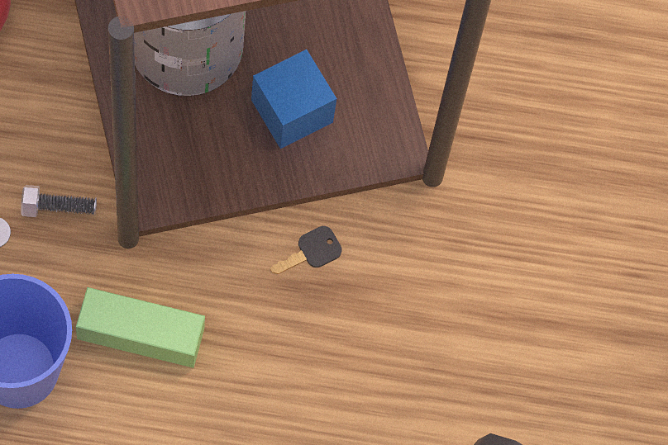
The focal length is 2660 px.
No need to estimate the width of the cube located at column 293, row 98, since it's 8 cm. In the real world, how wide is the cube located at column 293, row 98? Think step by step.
True span ≈ 8.0 cm, as given
No estimate is needed, so the answer is 8.0 cm.
